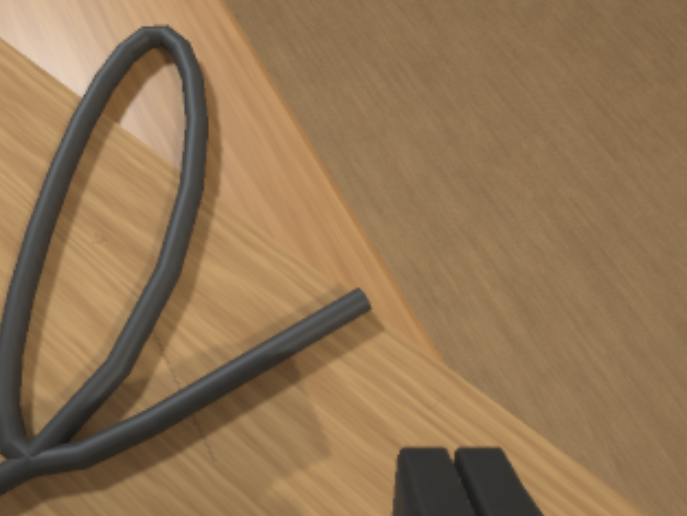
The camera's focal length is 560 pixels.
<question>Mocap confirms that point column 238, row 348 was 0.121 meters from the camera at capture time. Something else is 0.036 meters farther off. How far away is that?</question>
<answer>0.157 meters</answer>
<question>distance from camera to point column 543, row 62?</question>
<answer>1.29 meters</answer>
